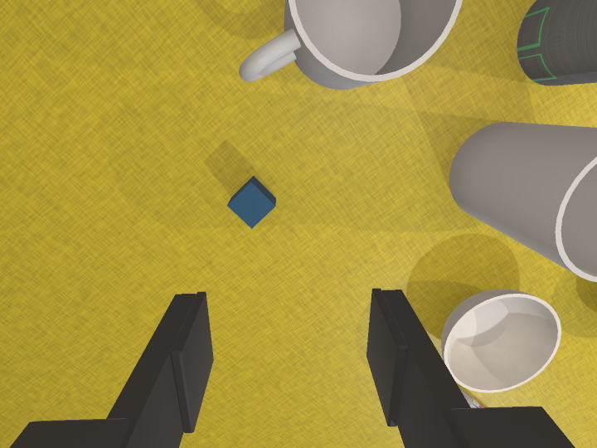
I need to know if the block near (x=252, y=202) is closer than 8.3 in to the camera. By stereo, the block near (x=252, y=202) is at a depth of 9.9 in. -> Nope
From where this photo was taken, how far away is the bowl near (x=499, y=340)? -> 13 in
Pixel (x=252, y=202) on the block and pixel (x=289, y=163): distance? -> 1.8 in
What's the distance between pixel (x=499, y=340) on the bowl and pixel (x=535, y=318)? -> 1.6 in
